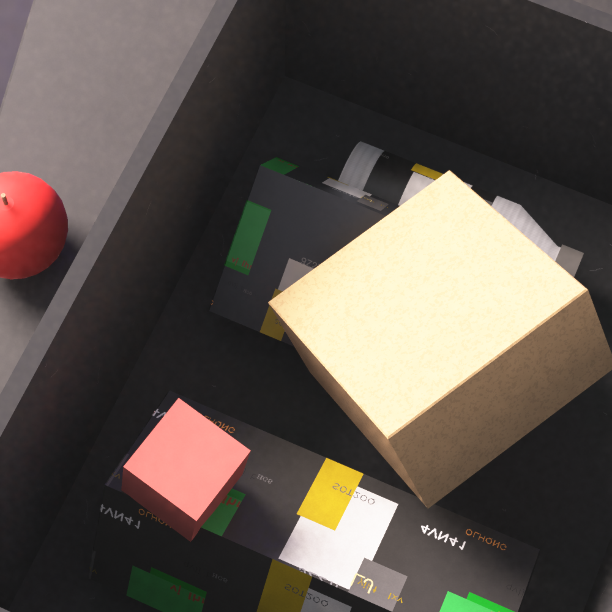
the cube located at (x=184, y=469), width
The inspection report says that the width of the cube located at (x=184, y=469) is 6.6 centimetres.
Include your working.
True size = 6.6 cm (your figure)
Answer: 6.6 cm
